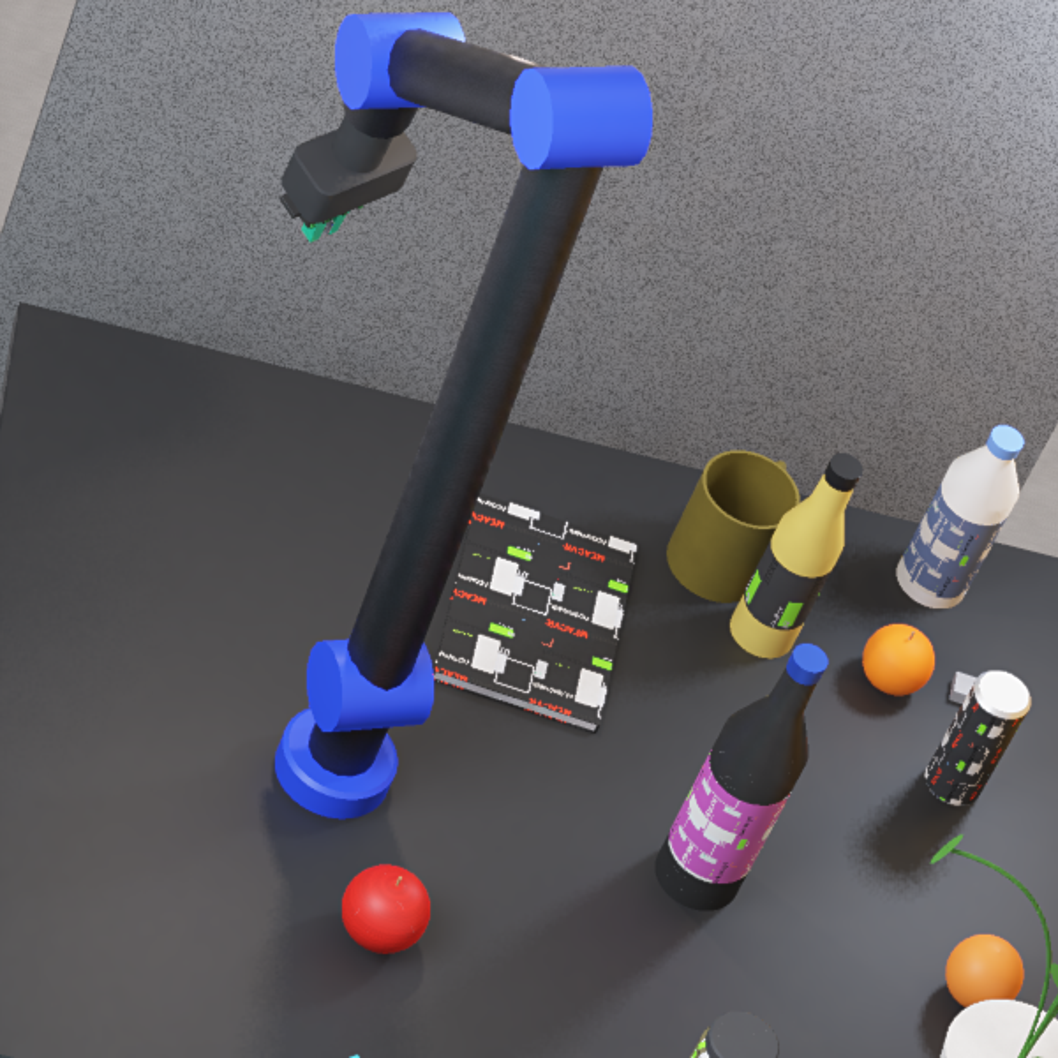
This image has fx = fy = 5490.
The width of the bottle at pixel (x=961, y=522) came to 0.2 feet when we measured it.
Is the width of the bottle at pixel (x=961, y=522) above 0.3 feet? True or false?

False

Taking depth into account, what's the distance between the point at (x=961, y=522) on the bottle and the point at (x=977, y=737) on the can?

0.7 feet

